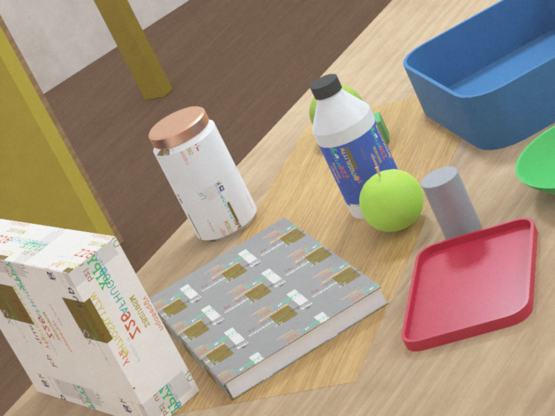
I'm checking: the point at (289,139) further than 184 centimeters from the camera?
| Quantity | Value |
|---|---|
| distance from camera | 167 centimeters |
No

